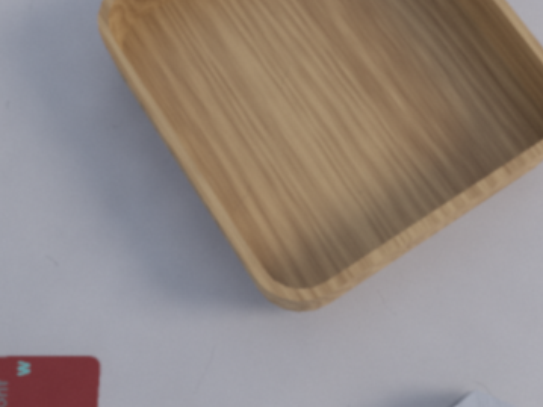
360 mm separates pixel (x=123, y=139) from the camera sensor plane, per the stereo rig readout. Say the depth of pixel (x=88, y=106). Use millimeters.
364 mm.

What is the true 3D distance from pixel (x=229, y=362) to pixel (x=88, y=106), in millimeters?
123 mm.

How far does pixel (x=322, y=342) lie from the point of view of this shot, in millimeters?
335 mm.

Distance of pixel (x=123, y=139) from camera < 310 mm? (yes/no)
No.

